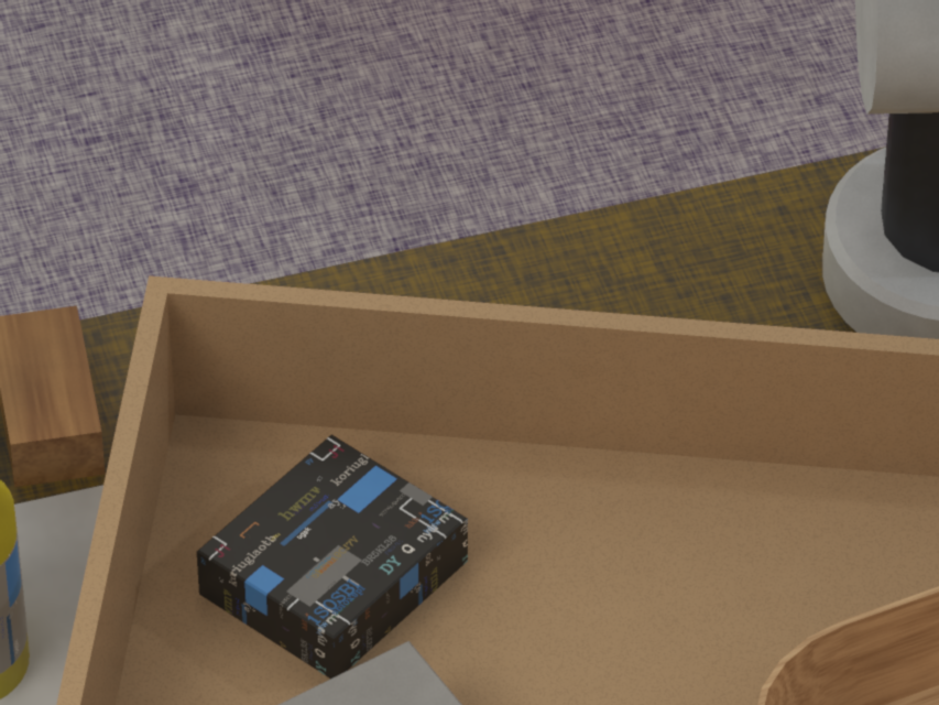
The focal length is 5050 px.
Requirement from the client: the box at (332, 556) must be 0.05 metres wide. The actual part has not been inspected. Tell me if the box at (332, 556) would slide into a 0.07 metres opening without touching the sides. nope
